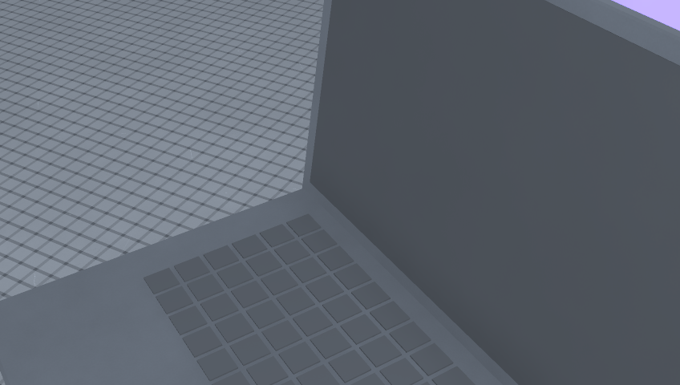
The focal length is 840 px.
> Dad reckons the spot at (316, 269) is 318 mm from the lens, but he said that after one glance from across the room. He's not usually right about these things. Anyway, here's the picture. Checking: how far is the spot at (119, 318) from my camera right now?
462 mm.
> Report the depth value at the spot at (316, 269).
490 mm.
